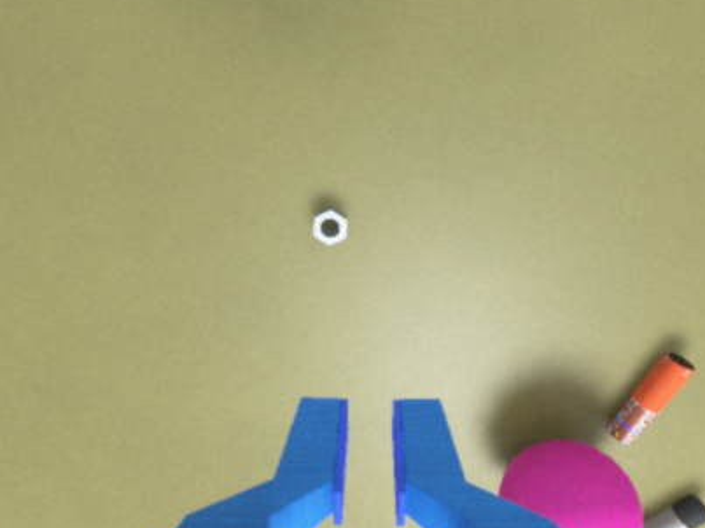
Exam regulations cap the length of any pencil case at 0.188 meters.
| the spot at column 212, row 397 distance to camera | 0.249 meters |
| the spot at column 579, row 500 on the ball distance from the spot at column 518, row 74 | 0.177 meters |
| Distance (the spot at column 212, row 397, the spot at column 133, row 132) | 0.131 meters |
